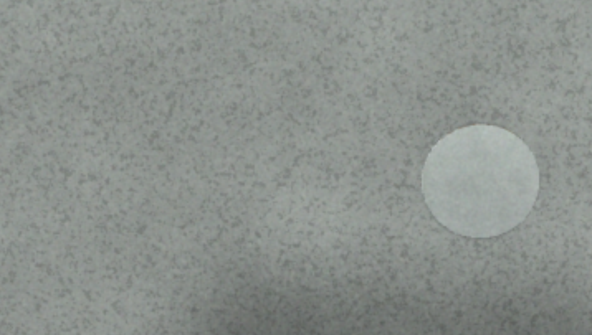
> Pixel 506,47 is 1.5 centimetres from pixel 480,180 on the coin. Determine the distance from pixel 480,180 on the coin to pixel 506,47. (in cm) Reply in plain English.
The direct distance between pixel 480,180 on the coin and pixel 506,47 works out to 1.5 centimetres.
